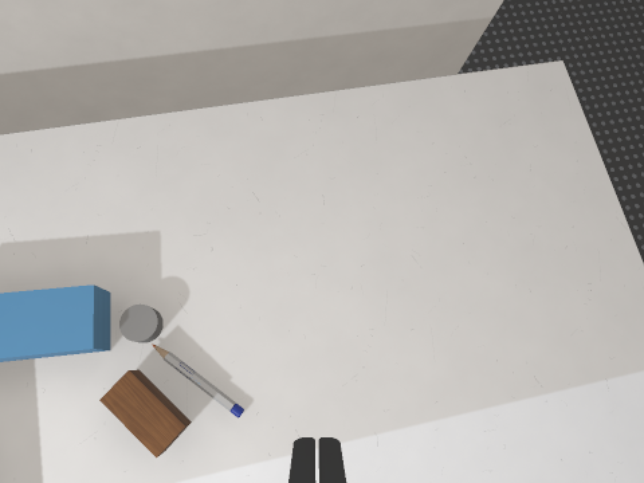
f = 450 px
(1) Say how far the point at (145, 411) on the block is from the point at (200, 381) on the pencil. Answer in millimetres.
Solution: That's roughly 47 mm.
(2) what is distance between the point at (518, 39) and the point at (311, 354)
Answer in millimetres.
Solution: The distance is about 1254 mm.
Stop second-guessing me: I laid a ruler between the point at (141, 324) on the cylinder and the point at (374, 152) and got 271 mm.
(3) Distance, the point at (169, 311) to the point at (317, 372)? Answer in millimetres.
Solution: 140 mm
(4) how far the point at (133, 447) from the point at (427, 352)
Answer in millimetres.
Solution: Straight line: 260 mm.
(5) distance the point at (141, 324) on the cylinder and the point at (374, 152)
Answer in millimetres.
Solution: Straight line: 271 mm.
